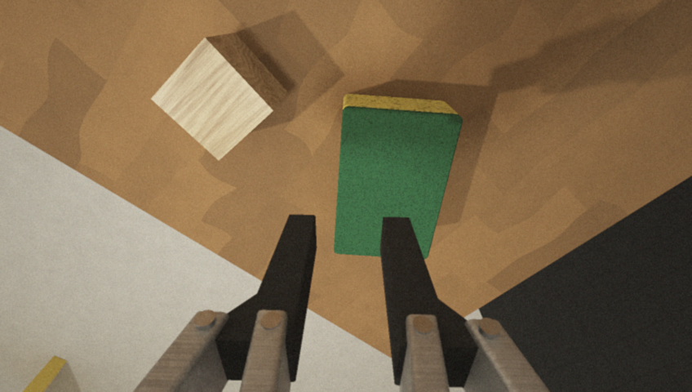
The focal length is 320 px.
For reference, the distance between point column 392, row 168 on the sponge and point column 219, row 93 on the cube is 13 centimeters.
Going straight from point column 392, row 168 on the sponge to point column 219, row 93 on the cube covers 13 centimeters.
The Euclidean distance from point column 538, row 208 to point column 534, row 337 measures 53 centimeters.
